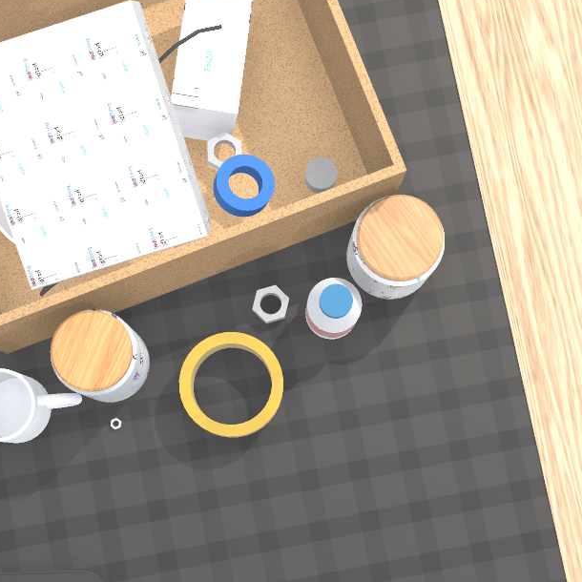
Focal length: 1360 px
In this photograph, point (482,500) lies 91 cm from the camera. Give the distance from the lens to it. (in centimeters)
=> 91 cm
